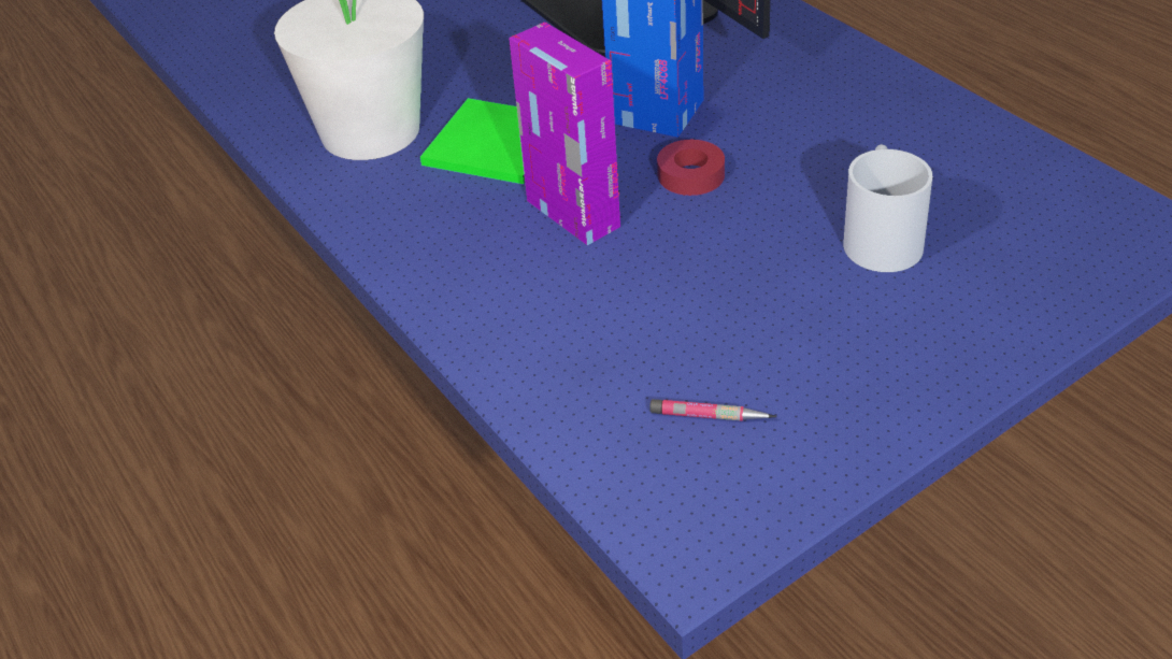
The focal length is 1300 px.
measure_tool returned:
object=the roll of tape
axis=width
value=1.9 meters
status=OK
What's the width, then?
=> I think there's been a mix-up: it looks like 0.062 meters, not 1.9 meters.
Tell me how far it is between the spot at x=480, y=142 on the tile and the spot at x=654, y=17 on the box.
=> approx. 0.213 meters
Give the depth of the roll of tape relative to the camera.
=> approx. 1.199 meters
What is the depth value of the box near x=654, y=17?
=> approx. 1.213 meters
